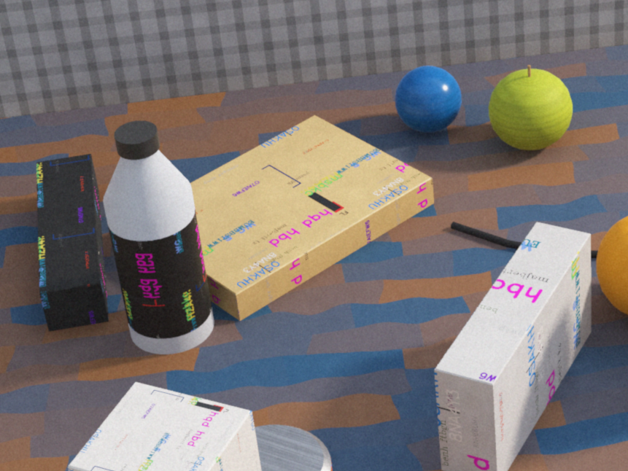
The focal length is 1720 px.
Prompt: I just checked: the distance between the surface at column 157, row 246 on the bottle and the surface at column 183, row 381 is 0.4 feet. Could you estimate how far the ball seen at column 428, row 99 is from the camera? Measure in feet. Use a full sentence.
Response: The camera is separated from the ball seen at column 428, row 99 by 5.5 feet.

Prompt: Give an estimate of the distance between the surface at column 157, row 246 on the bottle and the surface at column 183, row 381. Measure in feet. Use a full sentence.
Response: In the real scene, the surface at column 157, row 246 on the bottle and the surface at column 183, row 381 are separated by 0.4 feet, point to point.

